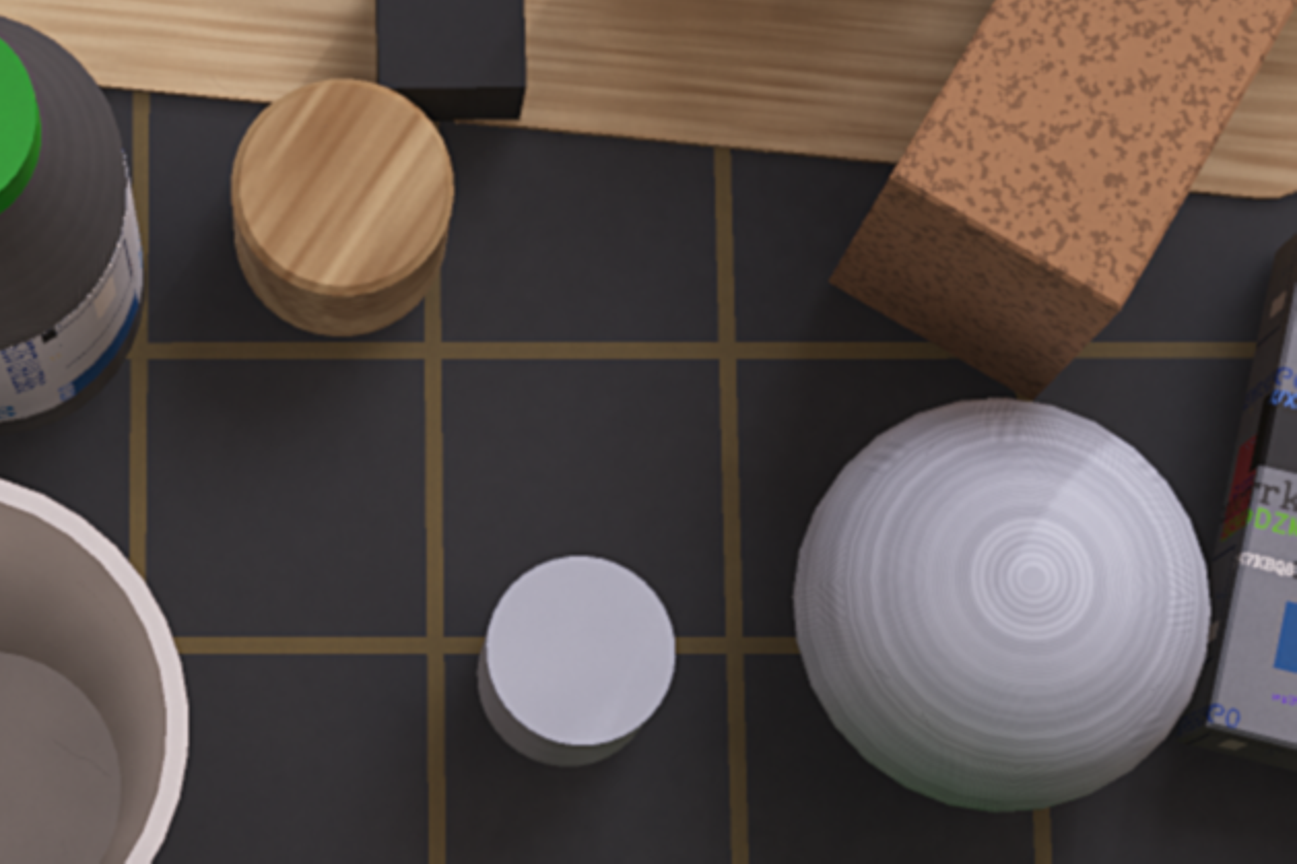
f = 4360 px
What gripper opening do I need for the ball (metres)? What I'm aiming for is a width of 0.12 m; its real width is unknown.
0.065

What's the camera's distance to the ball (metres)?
0.679

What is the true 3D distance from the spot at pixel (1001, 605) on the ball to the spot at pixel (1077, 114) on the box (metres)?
0.077

